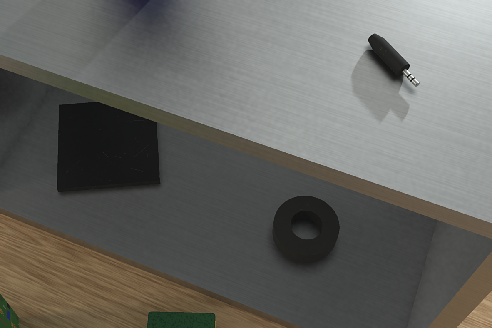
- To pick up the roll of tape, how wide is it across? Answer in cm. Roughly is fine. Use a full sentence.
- The roll of tape measures 7cm across.
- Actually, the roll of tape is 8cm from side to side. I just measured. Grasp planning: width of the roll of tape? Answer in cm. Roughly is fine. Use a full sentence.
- In reality, the roll of tape is 8cm wide.
